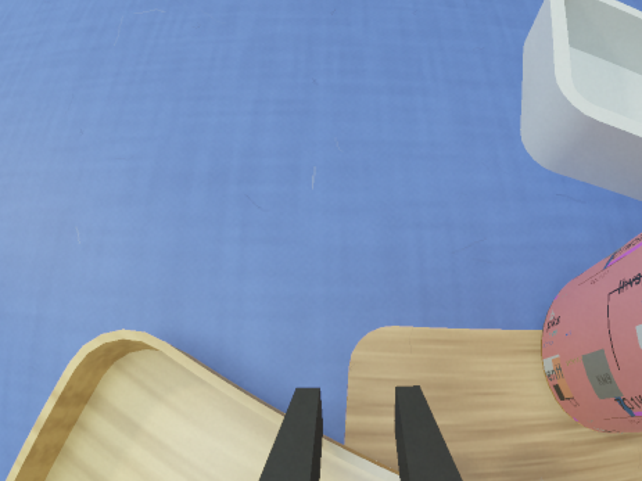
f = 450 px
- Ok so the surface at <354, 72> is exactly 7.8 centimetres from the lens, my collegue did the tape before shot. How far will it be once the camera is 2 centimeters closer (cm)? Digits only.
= 5.8
